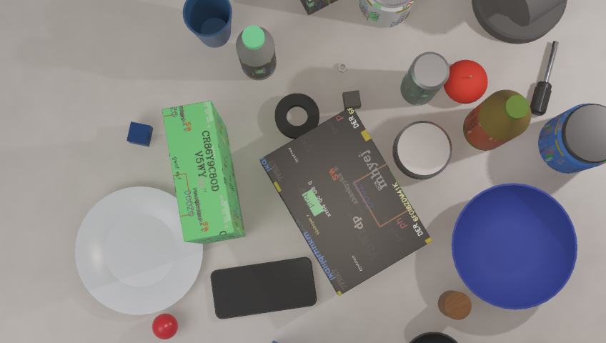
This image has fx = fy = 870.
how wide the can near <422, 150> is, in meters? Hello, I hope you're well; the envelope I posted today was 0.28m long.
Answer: For the can near <422, 150>, the width is 0.09m.
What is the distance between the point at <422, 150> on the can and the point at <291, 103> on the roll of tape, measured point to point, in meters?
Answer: The vector from the point at <422, 150> on the can to the point at <291, 103> on the roll of tape has a length of 0.21m.
